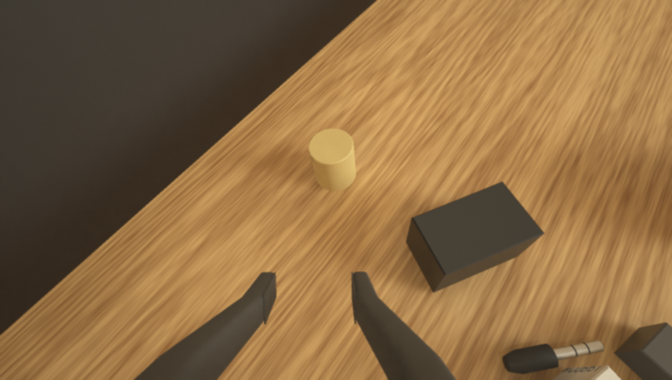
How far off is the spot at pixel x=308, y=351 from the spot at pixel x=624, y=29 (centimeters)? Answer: About 43.8 centimetres apart.
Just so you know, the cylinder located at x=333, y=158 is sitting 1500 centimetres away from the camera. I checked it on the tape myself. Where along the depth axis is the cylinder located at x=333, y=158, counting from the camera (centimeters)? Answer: About 23.4 centimetres, going by the photo. Is 1500 centimetres a typo?
